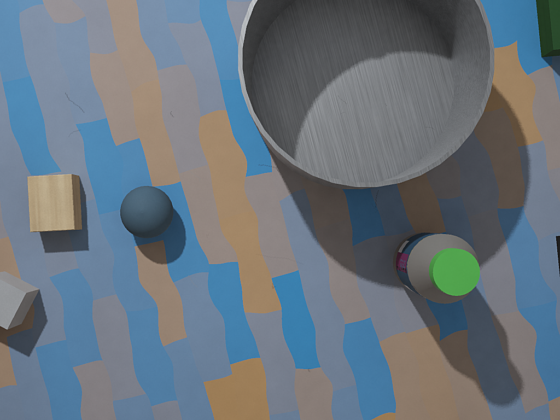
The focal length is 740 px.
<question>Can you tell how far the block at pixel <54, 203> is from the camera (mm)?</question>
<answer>562 mm</answer>
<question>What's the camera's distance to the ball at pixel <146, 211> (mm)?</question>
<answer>545 mm</answer>
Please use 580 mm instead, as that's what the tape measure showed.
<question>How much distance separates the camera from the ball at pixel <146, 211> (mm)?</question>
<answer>580 mm</answer>
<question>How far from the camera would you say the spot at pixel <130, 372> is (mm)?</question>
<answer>620 mm</answer>
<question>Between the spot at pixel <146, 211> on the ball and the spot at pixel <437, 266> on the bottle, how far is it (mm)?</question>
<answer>227 mm</answer>
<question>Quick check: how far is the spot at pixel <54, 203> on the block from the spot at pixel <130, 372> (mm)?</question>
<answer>154 mm</answer>
